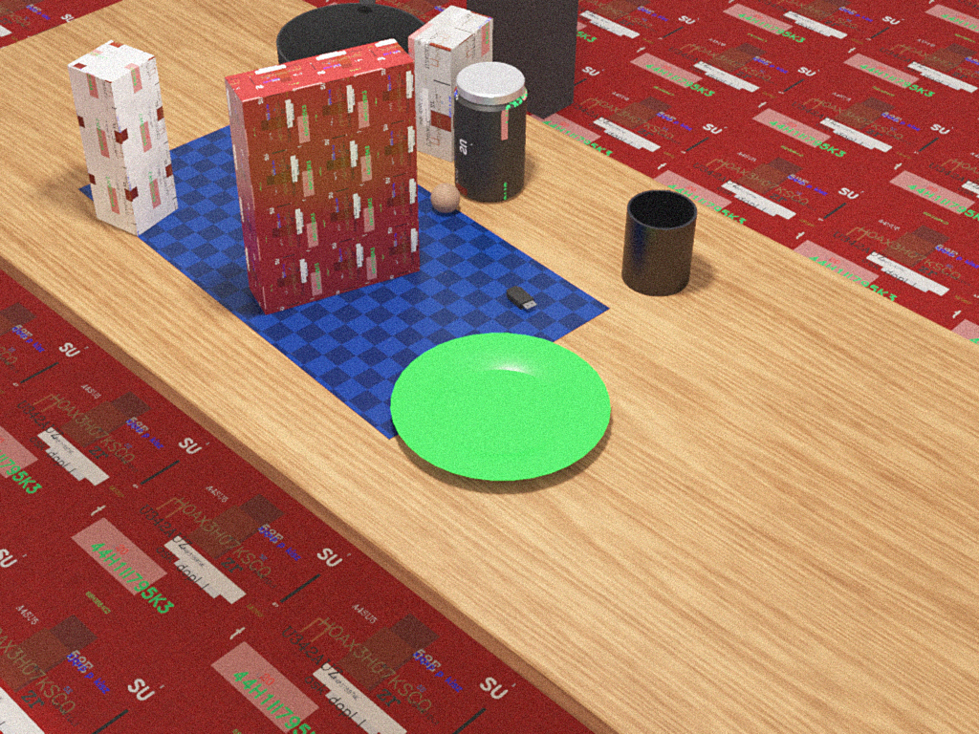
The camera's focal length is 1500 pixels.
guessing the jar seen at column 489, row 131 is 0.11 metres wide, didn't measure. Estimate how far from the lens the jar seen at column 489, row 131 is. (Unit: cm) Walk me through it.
Actual size ≈ 8.6 cm
Endpoints: (454, 132), (525, 132)
Size in the image = 525 - 454 = 71 px
Distance = focal length · actual size / size in the image = 1500 · 8.6 / 71 = 181.7 cm
